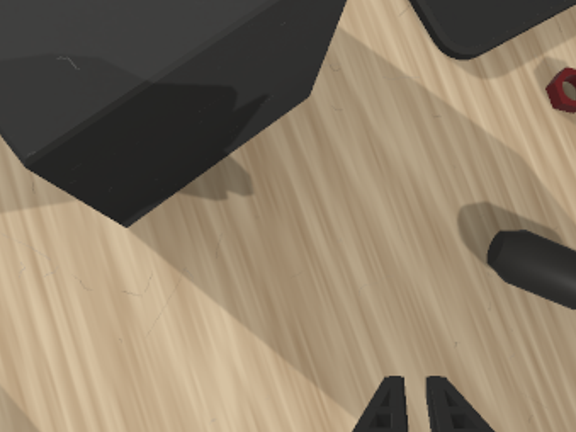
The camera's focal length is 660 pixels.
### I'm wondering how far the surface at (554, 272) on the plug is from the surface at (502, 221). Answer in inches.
1

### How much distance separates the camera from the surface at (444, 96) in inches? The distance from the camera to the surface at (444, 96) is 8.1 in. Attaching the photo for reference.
8.1

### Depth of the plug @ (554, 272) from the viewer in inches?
7.3

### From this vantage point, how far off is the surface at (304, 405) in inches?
7.6

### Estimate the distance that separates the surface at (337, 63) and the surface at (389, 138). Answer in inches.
1.1

